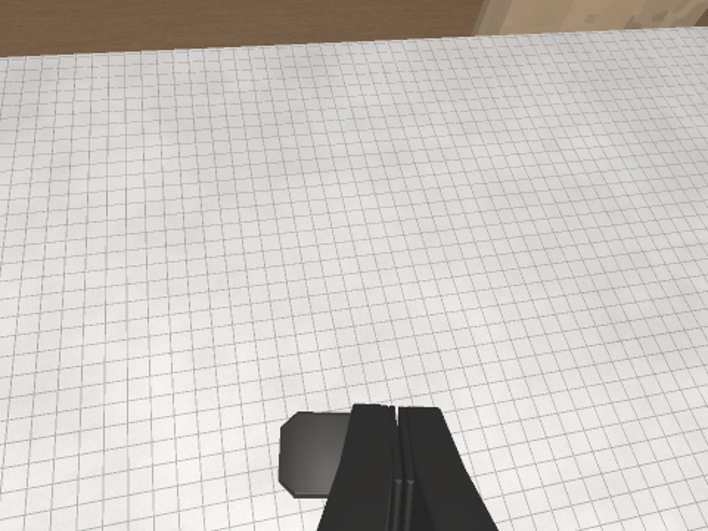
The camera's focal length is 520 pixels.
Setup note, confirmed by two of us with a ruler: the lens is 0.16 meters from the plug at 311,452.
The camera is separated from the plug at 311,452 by 0.16 meters.
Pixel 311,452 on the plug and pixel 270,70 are 0.18 meters apart.
